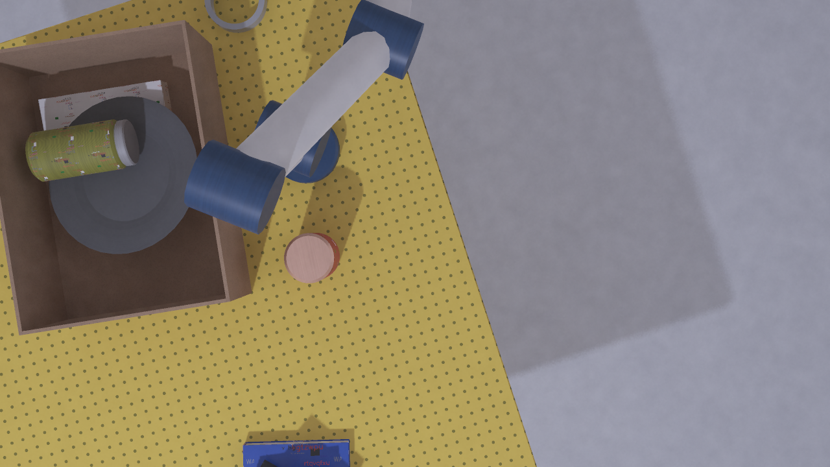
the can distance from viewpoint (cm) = 132
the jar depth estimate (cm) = 130
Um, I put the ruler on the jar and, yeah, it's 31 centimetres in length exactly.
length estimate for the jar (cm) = 31
